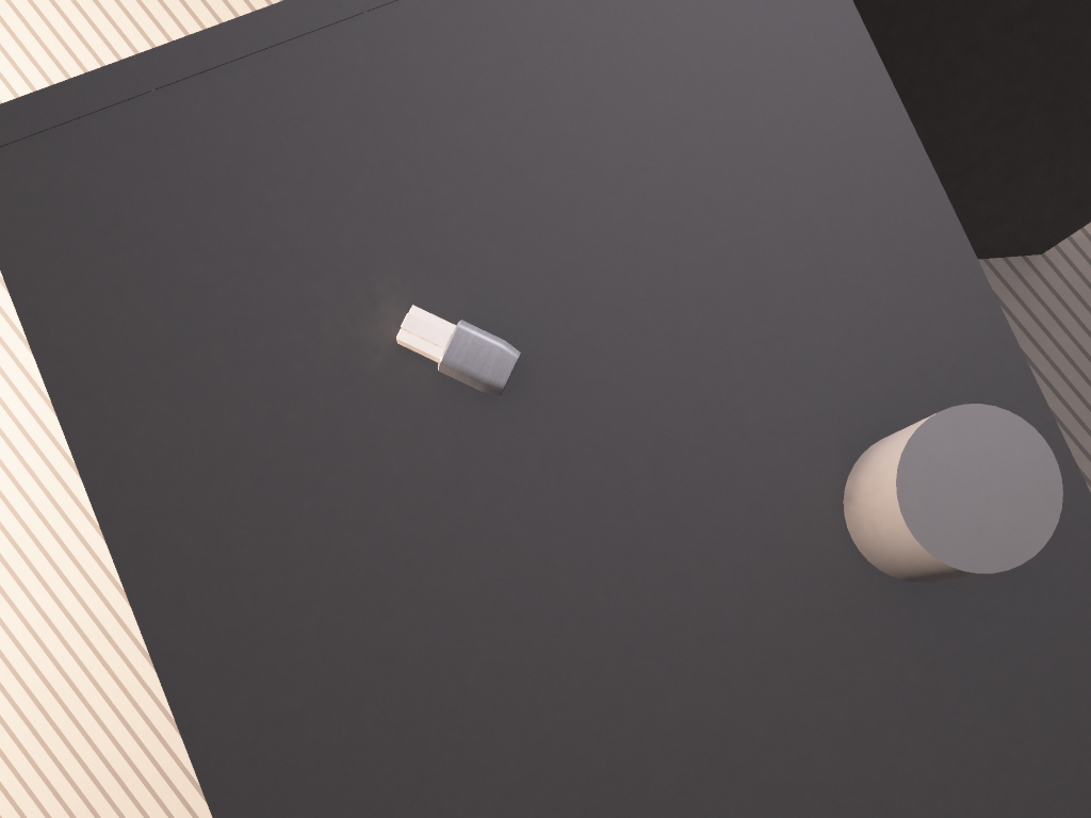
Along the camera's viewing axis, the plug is 43.1 cm out.
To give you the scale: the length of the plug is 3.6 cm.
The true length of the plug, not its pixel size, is 3.6 cm.
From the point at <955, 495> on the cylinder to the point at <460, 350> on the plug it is 14.9 cm.
